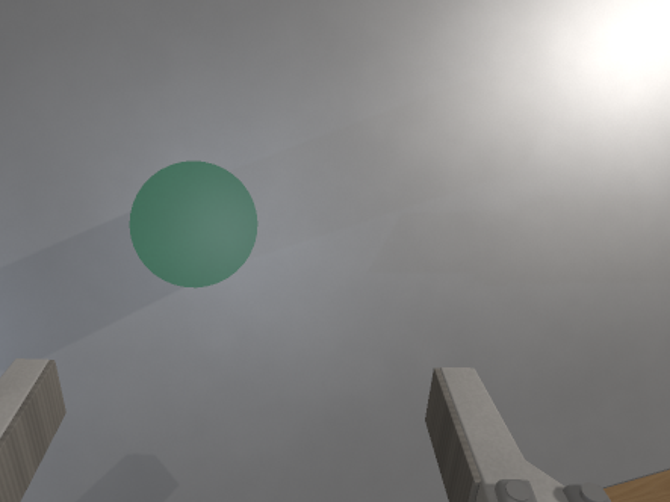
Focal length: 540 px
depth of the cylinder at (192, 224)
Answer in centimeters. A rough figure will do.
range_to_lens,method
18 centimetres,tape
18 centimetres, as you mentioned.
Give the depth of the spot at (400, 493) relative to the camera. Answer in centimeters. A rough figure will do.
That's 28 centimetres.
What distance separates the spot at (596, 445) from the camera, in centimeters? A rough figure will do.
30 centimetres from the camera.
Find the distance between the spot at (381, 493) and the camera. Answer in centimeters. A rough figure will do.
The depth is 28 centimetres.
